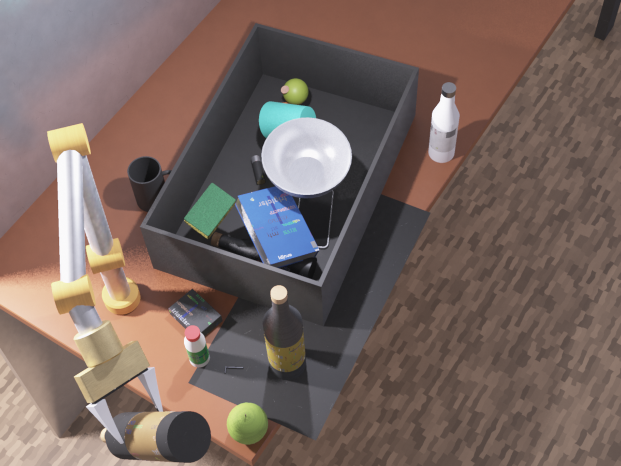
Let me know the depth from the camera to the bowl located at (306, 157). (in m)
2.29
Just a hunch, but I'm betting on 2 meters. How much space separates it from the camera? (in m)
2.29
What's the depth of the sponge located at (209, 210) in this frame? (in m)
2.19
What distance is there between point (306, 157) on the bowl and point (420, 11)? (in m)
0.62
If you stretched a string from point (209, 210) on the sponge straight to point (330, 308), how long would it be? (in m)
0.33
